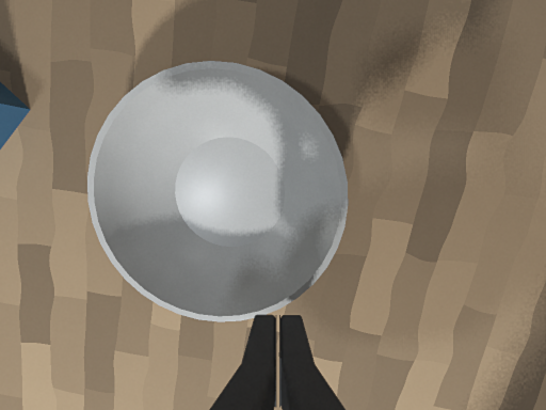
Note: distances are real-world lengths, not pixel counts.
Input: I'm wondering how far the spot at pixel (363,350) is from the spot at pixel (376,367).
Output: around 0.6 inches
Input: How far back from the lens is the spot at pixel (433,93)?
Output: around 5.5 inches
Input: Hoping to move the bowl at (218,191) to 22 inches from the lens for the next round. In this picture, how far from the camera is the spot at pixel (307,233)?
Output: around 5.4 inches
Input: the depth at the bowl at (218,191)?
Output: around 5.9 inches
